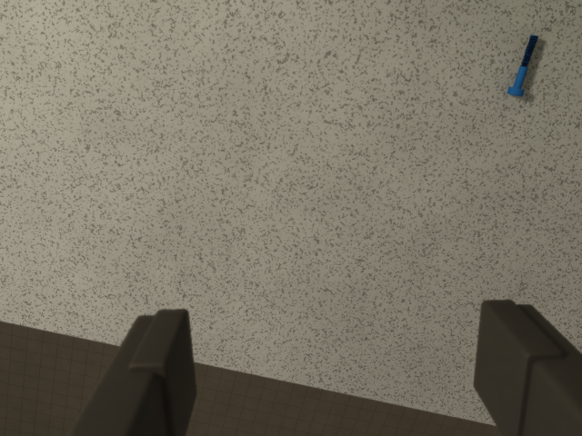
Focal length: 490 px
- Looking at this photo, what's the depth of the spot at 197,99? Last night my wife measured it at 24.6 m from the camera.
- I think there's been a mix-up: it looks like 24.6 cm, not 24.6 m.
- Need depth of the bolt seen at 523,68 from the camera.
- 23.5 cm from the camera.
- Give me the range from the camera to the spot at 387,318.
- About 28.8 cm from the camera.
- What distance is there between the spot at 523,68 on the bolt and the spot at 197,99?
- I'd say 16 cm.
